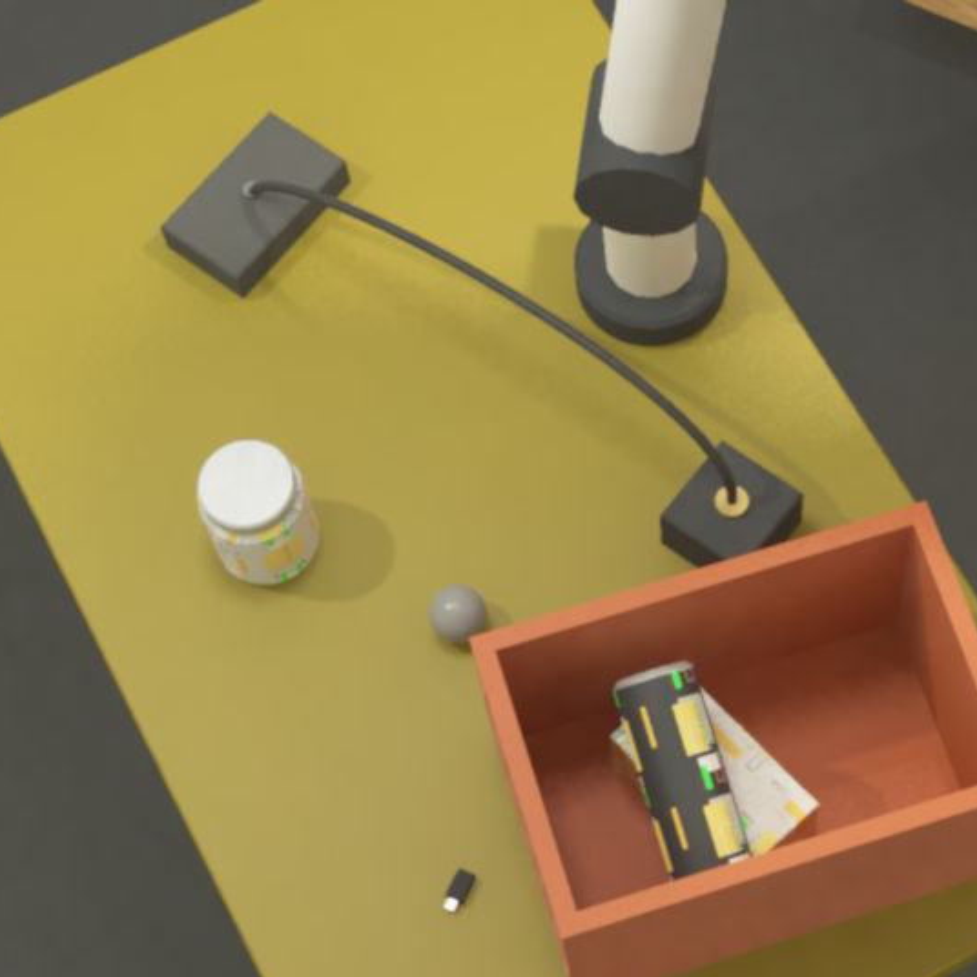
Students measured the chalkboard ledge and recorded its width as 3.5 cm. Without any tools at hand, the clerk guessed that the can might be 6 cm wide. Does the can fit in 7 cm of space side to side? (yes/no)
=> yes
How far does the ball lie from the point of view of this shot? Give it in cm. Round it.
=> 174 cm
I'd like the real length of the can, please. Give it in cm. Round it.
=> 13 cm
